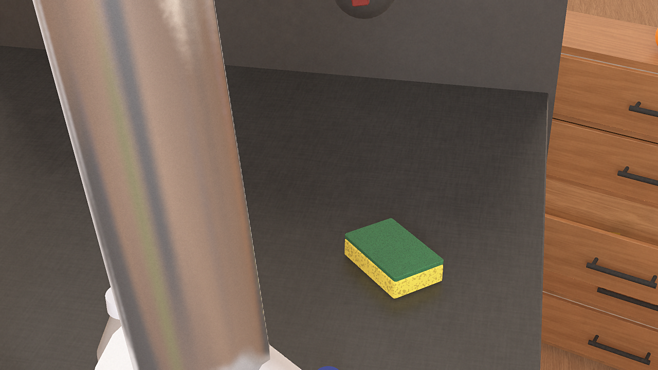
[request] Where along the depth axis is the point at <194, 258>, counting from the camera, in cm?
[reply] 47.9 cm
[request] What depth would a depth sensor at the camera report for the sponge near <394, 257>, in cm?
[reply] 102.9 cm
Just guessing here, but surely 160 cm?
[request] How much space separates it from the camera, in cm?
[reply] 102.9 cm
